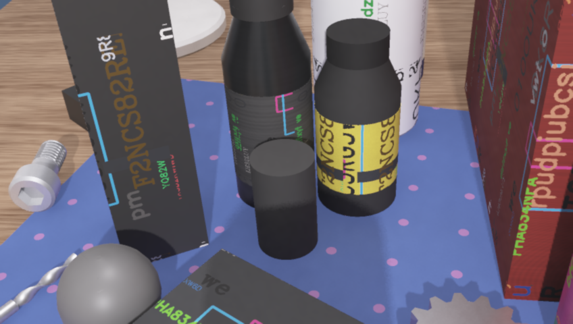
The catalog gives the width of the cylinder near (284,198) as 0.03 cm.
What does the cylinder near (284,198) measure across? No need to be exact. 0.03 cm can't be right. It looks like about 0.03 m.
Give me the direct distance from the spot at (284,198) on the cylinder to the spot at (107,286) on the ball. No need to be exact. 0.09 m
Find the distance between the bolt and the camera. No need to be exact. 0.34 m
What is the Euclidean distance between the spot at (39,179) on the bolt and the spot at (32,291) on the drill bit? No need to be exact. 0.07 m
